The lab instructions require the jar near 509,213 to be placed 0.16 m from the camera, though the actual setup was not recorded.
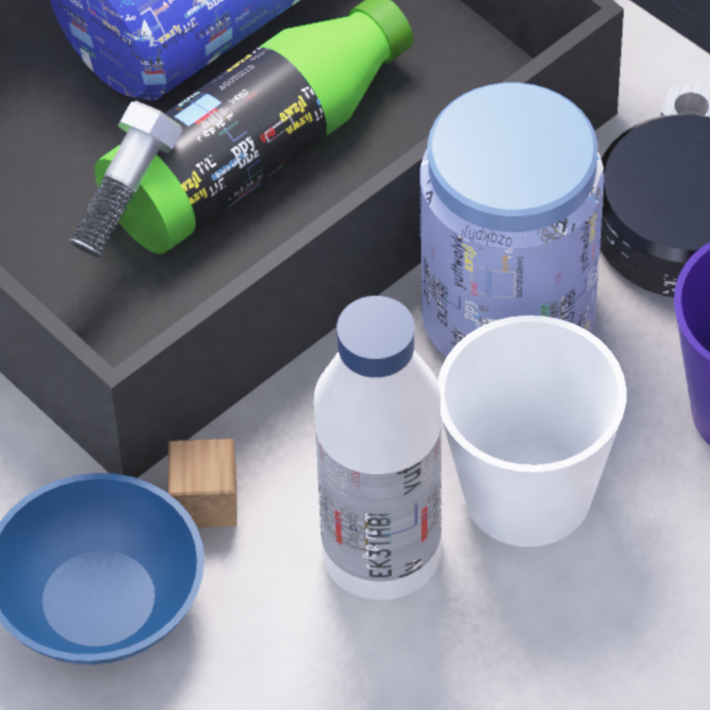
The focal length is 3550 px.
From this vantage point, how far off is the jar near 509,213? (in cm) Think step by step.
Actual span ≈ 7.6 cm
Opposite edges: (422, 221), (601, 219)
Apparent span = sqrt((601 - 422)^2 + (221 - 219)^2) = 179 px
Depth = focal length * actual span / apparent span = 3550 * 7.6 / 179 = 150.7 cm
